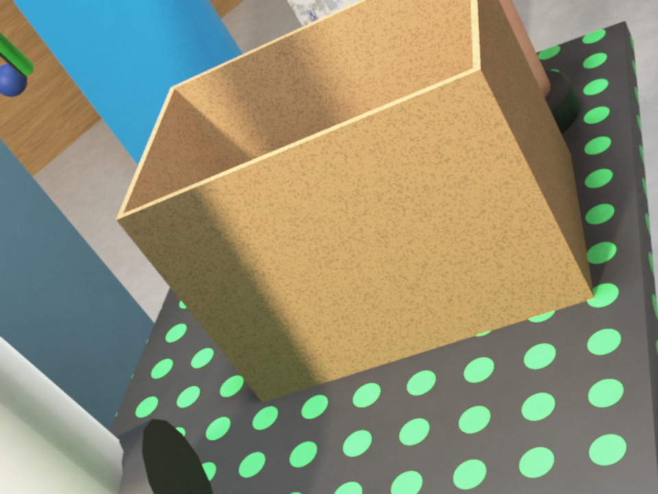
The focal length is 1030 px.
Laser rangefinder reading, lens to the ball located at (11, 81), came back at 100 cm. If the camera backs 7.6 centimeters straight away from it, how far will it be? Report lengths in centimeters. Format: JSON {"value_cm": 107.6}
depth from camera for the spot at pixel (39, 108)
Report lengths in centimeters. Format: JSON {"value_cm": 491.2}
